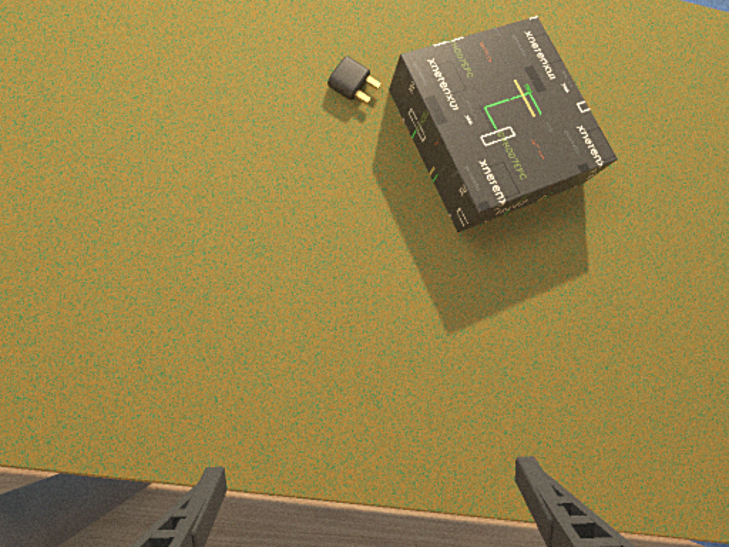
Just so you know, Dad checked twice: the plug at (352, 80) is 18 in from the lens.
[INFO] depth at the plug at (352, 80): 18 in
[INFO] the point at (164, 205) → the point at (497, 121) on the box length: 12 in
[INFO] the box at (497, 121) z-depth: 17 in
